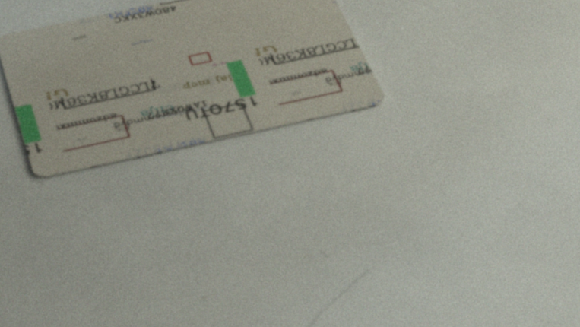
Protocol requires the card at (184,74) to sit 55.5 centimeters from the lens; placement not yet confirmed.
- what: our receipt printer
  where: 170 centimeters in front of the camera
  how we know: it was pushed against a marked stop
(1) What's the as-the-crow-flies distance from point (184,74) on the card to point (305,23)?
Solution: Around 3.5 centimeters.
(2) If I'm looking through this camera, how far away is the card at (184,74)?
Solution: It's roughly 45.5 centimeters from the lens.
